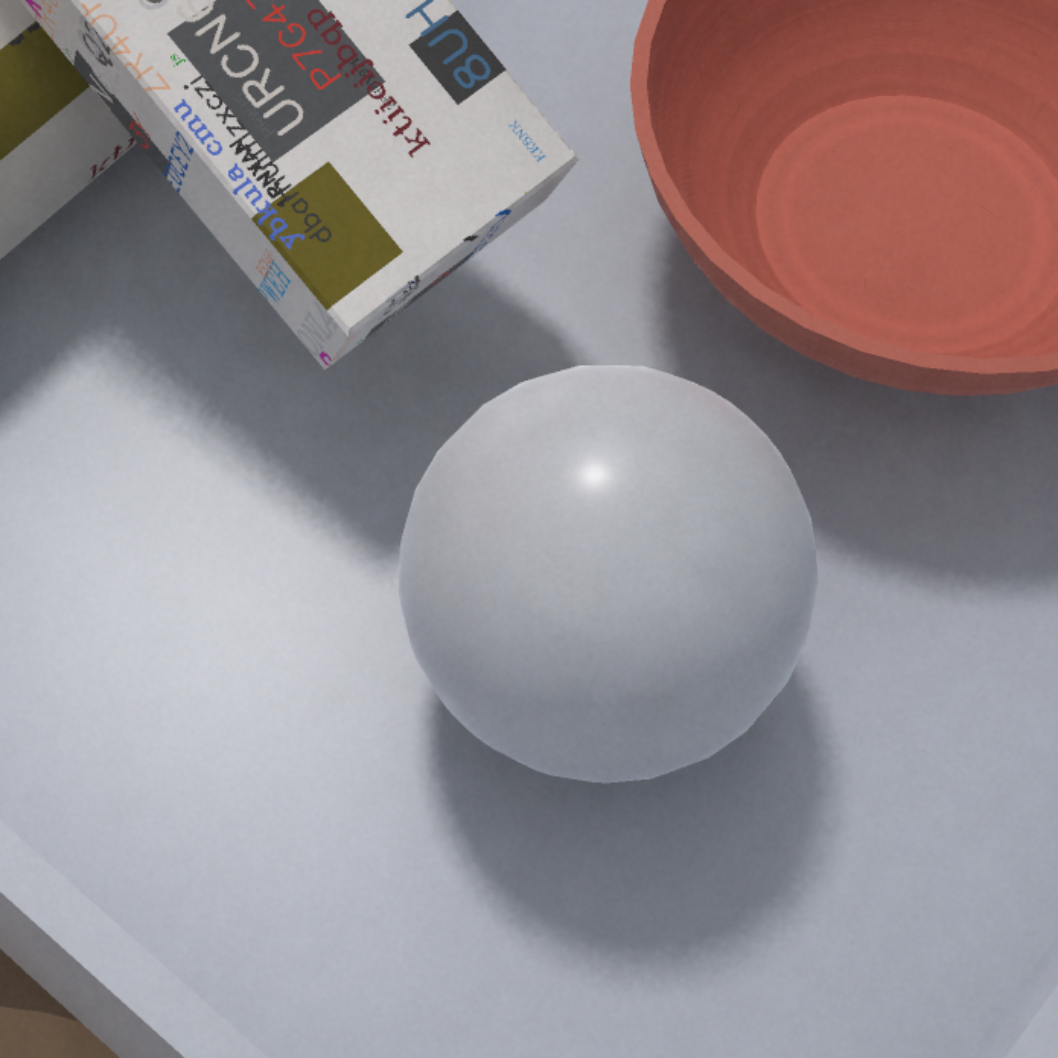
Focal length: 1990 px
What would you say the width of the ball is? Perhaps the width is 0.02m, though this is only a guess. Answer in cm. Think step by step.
Depth ≈ 30.7 cm
Opposite edges: (399, 573), (816, 573)
Span in pixels = 816 - 399 = 417 px
Physical span = depth · span in pixels / focal length = 30.7 · 417 / 1990 = 6.4 cm
